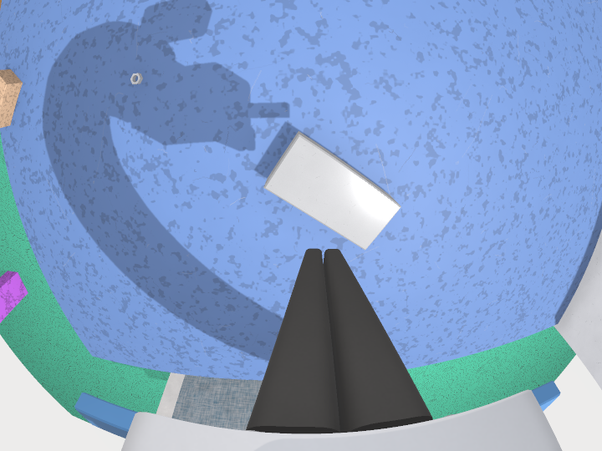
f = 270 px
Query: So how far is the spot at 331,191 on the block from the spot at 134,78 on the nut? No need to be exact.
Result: In the real scene, the spot at 331,191 on the block and the spot at 134,78 on the nut are separated by 0.2 metres, point to point.
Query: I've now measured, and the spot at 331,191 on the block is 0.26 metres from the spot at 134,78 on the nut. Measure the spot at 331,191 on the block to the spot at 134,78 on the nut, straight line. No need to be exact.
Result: As the crow flies, the spot at 331,191 on the block to the spot at 134,78 on the nut is 0.26 metres.
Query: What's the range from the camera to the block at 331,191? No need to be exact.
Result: The block at 331,191 is at a depth of 0.26 metres.
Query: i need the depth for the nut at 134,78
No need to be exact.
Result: Seen from the camera, the nut at 134,78 lies at a depth of 0.23 metres.
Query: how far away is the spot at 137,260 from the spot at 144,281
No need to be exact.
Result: In the real scene, the spot at 144,281 and the spot at 137,260 are separated by 0.04 metres, point to point.
